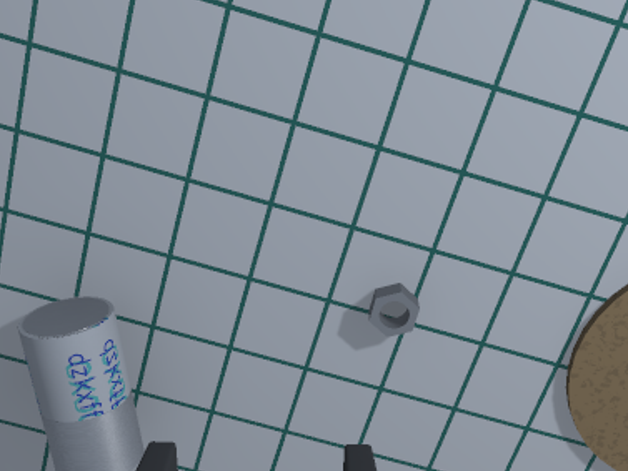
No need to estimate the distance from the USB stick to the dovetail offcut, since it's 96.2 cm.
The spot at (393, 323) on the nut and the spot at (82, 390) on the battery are 11.2 cm apart.
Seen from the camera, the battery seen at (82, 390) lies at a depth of 27.7 cm.
